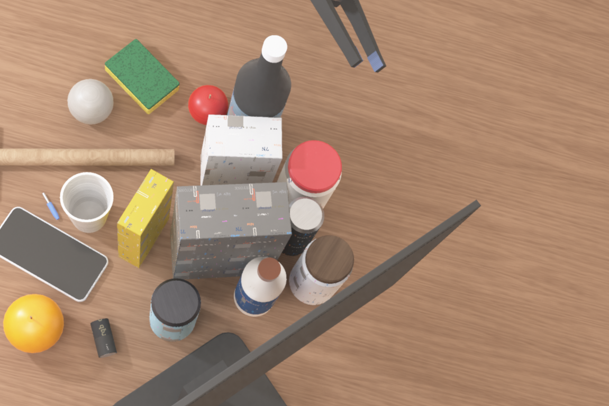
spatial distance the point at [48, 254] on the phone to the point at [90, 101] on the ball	0.23 m.
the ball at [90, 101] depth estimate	1.48 m.
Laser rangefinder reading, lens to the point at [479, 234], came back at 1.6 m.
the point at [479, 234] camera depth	1.6 m.
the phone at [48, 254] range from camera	1.47 m.
